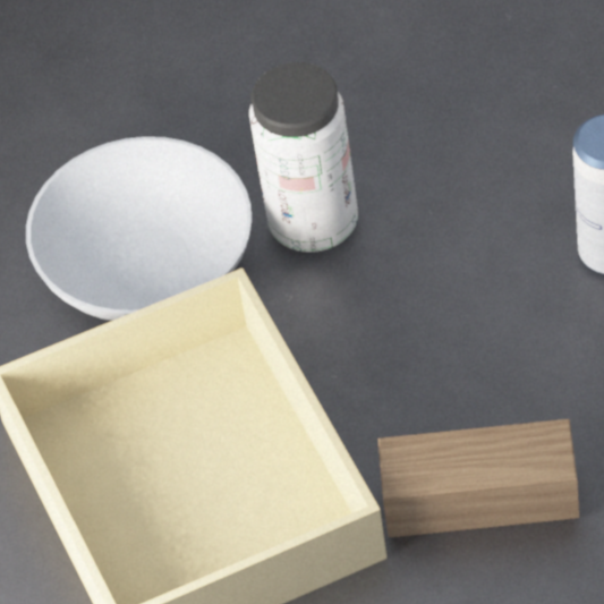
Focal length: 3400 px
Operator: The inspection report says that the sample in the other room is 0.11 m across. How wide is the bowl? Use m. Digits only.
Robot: 0.17
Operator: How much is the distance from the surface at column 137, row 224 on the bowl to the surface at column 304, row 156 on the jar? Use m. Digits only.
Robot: 0.18
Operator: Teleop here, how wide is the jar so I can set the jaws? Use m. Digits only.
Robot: 0.07
